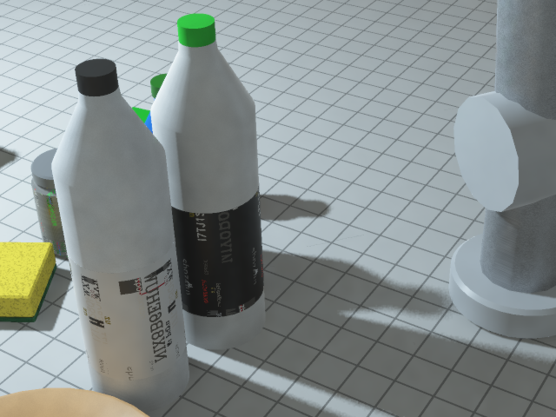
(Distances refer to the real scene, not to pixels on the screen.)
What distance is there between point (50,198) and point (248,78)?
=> approximately 46 cm
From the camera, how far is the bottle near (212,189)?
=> approximately 83 cm
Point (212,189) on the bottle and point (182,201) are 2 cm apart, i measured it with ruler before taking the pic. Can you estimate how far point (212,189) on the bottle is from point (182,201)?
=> 2 cm
